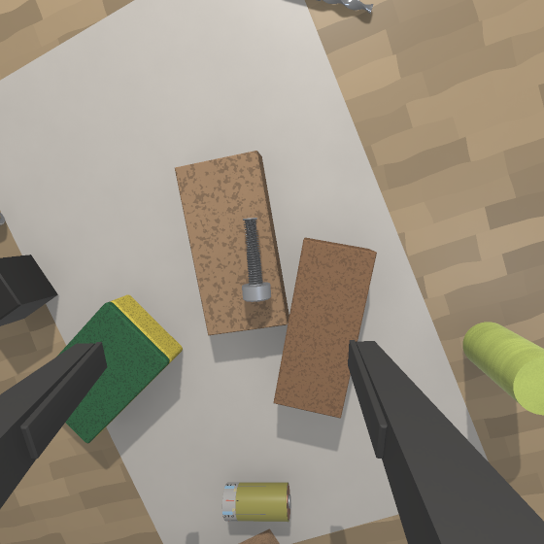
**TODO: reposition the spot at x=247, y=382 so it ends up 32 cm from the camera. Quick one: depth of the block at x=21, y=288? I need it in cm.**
The range from the camera to the block at x=21, y=288 is 26 cm.

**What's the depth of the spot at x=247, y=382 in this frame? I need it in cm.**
The range from the camera to the spot at x=247, y=382 is 28 cm.

